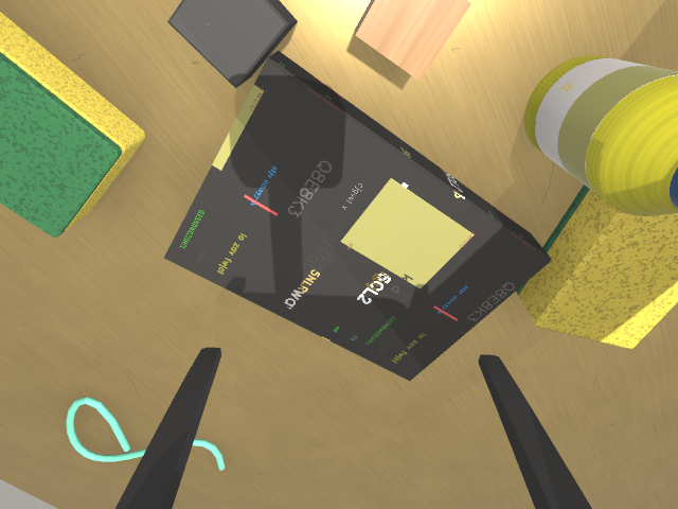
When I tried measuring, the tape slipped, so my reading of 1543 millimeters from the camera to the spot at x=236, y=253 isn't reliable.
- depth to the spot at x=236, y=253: 236 millimeters
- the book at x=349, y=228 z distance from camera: 225 millimeters
